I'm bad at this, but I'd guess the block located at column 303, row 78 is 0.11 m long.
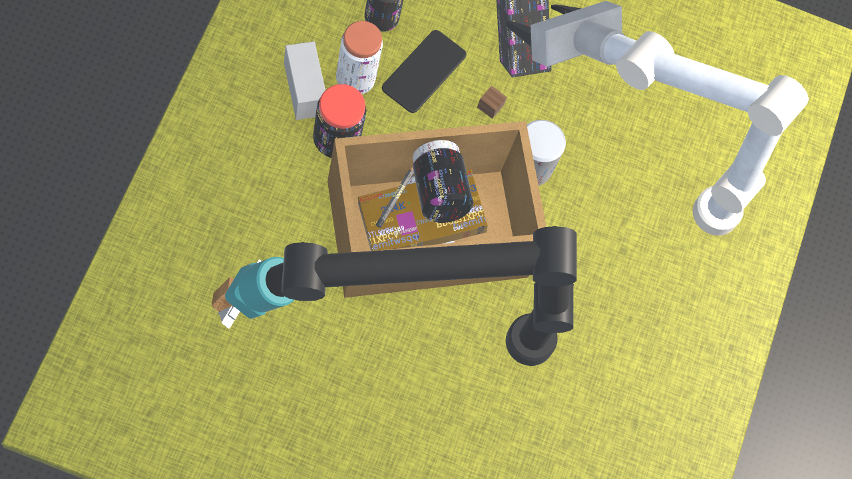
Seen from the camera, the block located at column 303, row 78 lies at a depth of 2.44 m.
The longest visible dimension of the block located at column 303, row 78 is 0.12 m.
